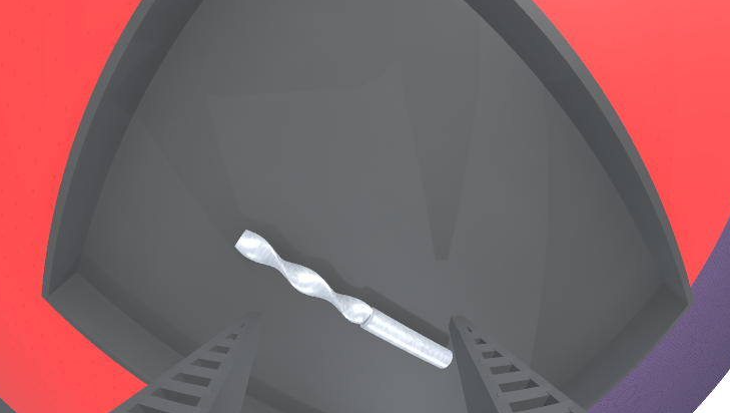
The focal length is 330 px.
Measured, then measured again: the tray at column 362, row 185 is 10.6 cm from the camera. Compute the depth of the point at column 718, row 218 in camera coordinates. 12.3 cm
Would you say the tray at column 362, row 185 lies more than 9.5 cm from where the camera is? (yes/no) Yes
